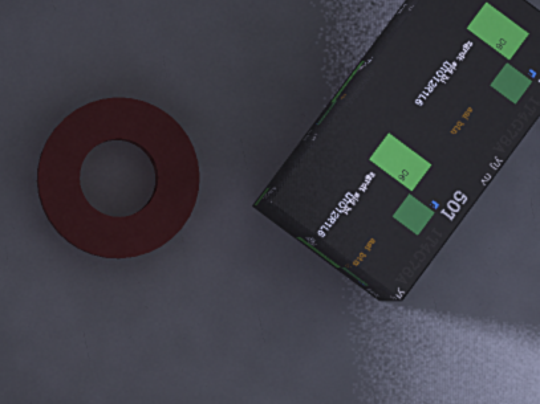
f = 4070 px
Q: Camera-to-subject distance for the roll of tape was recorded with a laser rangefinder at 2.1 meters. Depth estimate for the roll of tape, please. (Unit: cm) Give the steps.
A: Depth ≈ 210.0 cm (from the question)
There's nothing to calculate: the depth is 210.0 cm.
